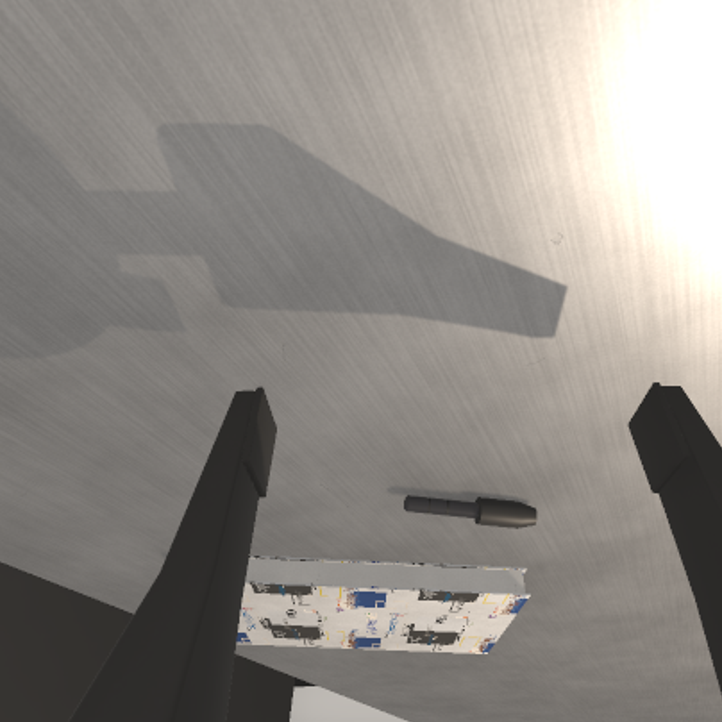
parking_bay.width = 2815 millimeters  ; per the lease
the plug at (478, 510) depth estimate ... 202 millimeters.
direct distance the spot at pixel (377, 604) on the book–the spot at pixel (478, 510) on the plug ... 106 millimeters.
